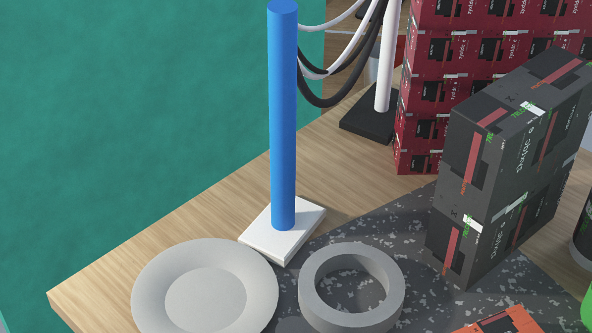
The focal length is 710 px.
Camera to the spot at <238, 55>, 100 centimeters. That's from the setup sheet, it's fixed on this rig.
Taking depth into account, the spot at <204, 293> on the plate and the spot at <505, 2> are 40.6 centimeters apart.
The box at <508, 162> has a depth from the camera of 59.9 centimeters.
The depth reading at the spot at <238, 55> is 100 centimeters.
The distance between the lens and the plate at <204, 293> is 69.5 centimeters.
